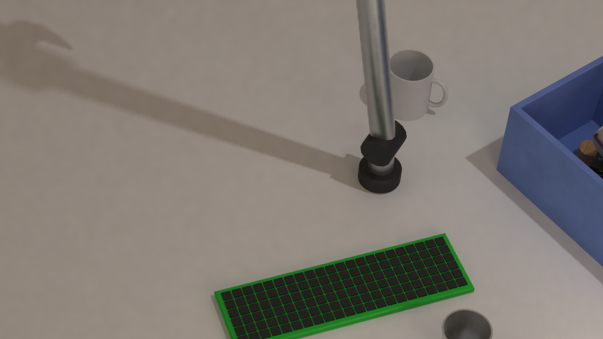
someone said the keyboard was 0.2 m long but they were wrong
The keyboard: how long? Looks like 0.43 m.
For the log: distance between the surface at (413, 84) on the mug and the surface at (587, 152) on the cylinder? approx 0.35 m
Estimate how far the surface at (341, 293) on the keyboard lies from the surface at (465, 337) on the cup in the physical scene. About 0.23 m.
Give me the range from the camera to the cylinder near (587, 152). The depth is 2.47 m.
